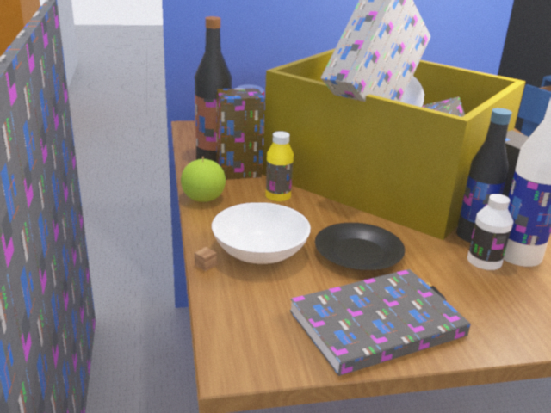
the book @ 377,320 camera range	83 cm
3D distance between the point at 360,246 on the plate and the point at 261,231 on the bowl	17 cm
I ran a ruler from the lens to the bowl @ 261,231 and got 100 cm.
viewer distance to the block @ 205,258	90 cm
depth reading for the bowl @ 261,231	100 cm
